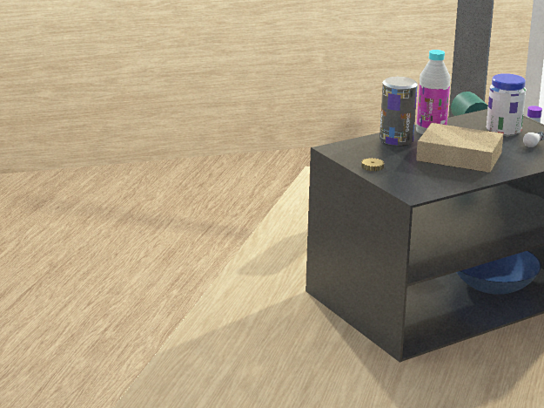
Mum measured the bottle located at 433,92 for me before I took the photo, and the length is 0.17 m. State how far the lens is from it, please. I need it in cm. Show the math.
Real span = 17.0 cm (from the question)
Endpoints: (431, 123), (437, 50)
Span in pixels = sqrt((437 - 431)^2 + (123 - 50)^2) = 73 px
Focal length ≈ 1210 px
Depth = focal length * real span / span in pixels = 1210 * 17.0 / 73 = 281.8 cm
